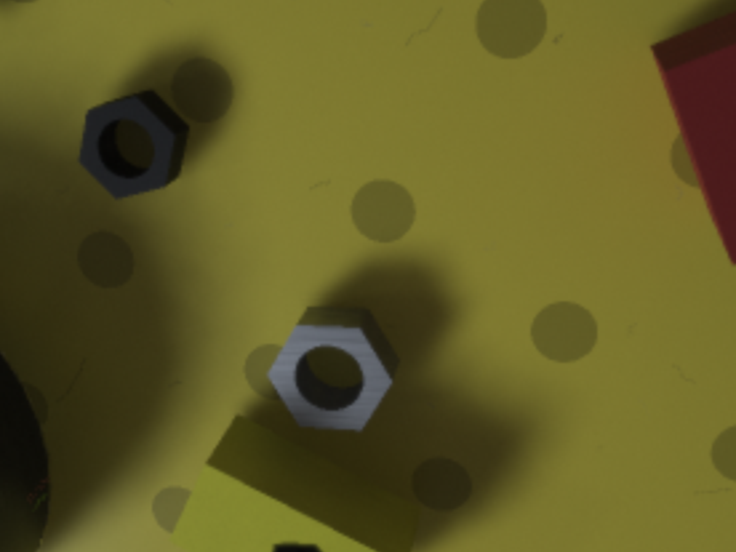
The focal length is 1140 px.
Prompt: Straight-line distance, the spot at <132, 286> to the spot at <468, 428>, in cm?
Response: around 6.7 centimetres

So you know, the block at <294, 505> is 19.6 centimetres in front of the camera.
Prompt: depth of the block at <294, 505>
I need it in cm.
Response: 19.6 centimetres

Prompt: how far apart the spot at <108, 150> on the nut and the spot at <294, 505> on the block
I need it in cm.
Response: around 7 centimetres

